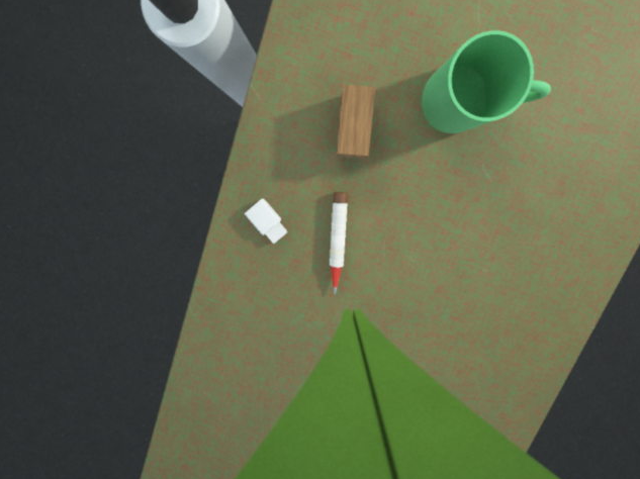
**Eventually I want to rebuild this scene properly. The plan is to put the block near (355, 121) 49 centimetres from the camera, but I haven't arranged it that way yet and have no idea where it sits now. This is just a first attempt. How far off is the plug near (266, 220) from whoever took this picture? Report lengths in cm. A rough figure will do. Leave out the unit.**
41

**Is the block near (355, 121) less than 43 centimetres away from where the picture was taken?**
Yes.

